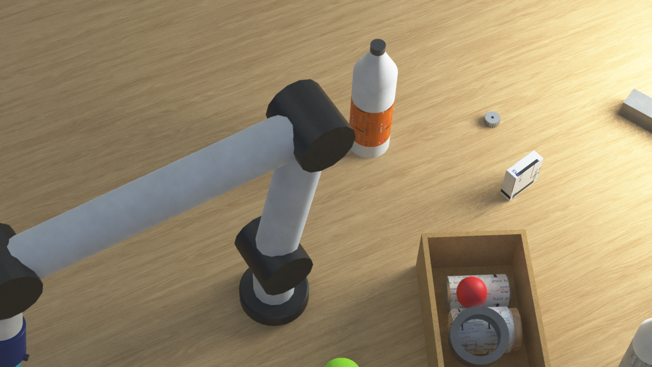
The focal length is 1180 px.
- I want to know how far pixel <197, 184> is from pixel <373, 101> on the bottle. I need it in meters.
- around 0.6 meters
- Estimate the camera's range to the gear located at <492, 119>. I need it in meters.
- around 2.53 meters
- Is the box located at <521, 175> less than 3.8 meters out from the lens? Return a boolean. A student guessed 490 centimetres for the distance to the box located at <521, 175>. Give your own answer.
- true
